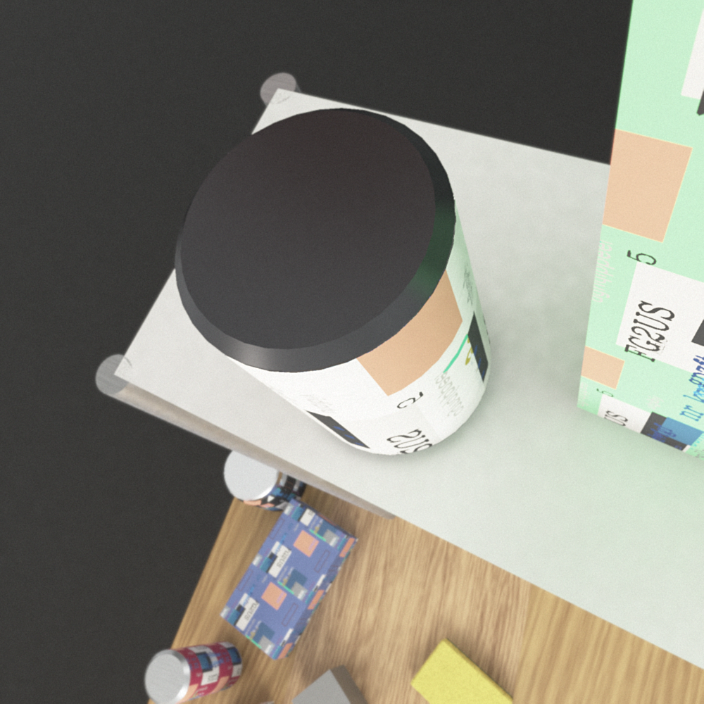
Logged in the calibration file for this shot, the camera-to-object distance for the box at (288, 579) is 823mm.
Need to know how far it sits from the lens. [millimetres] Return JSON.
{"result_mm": 823}
